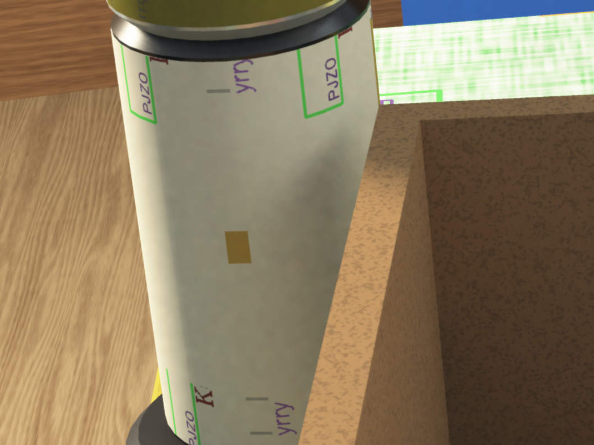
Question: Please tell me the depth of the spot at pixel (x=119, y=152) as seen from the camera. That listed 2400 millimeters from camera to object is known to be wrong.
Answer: 3033 millimeters

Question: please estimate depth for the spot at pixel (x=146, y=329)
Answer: 2642 millimeters

